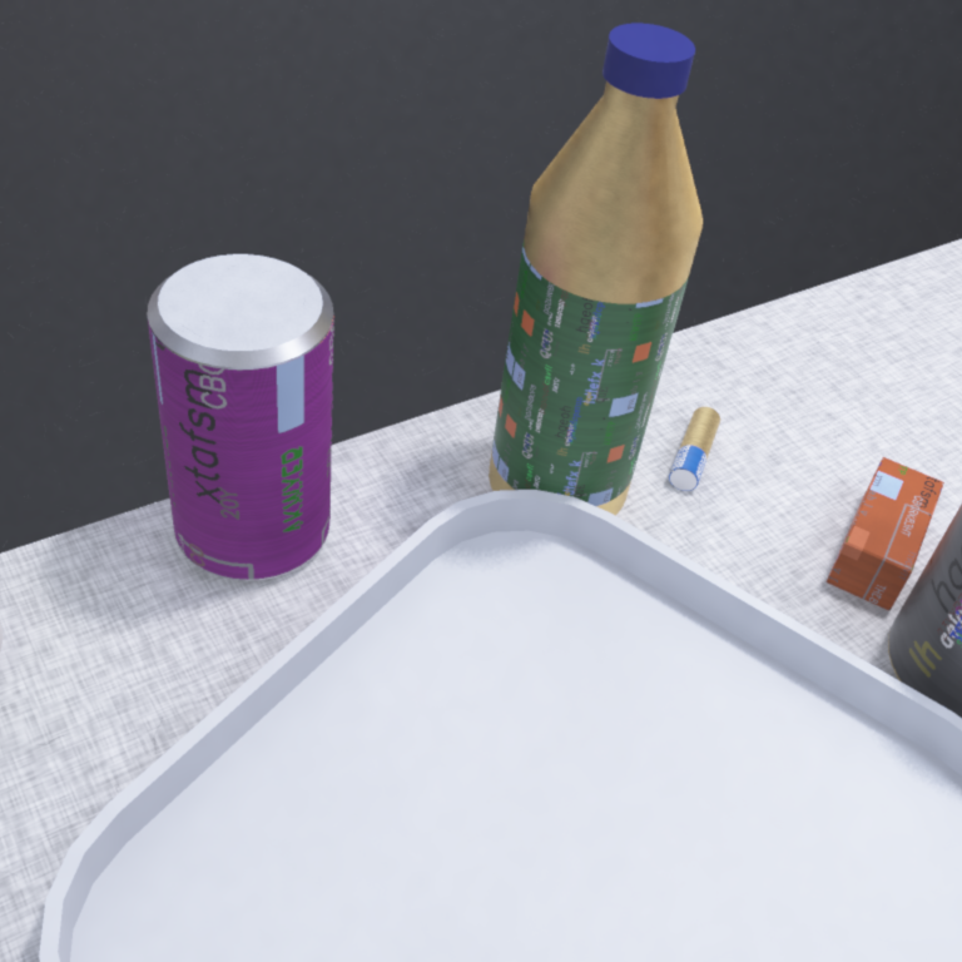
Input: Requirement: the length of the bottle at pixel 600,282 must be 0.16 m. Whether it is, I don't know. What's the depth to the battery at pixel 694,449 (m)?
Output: The camera depth at the battery at pixel 694,449 is 0.548 m.
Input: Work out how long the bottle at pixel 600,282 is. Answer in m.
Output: The longest visible dimension of the bottle at pixel 600,282 is 0.194 m.
